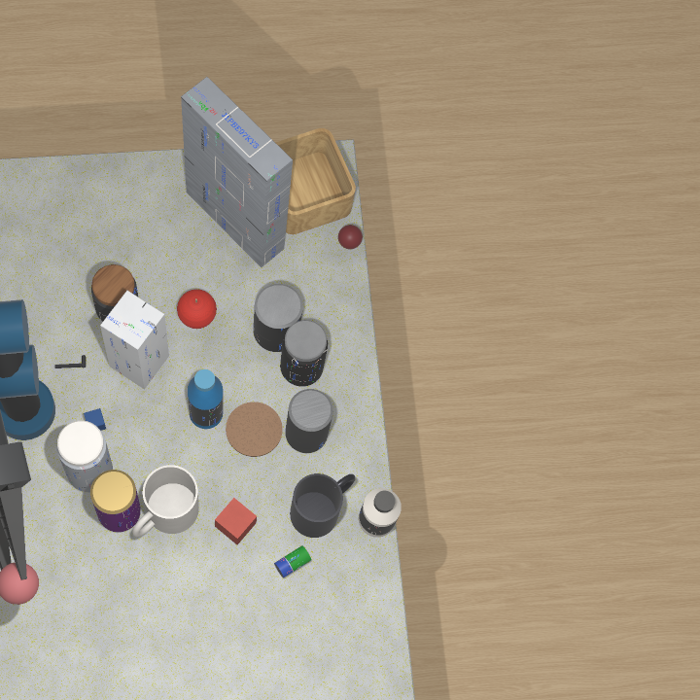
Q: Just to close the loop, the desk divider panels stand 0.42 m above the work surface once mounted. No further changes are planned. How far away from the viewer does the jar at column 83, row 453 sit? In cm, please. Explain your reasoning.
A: True span ≈ 6.6 cm
Edge pixels: (63, 464), (106, 446)
Span in the image = sqrt((106 - 63)^2 + (464 - 446)^2) = 47 px
Focal length ≈ 1380 px
Depth = focal length * true span / span in the image = 1380 * 6.6 / 47 = 193.8 cm
